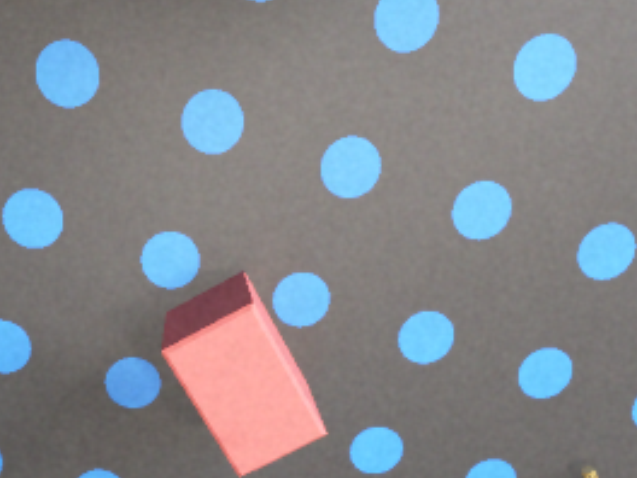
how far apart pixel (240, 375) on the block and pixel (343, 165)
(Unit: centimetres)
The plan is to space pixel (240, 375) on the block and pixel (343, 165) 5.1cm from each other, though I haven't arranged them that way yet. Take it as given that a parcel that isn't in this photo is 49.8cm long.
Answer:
They're about 8cm apart.
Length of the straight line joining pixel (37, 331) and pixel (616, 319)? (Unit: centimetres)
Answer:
Straight line: 21.2cm.
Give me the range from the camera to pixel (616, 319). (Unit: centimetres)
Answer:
That's 25.6cm.
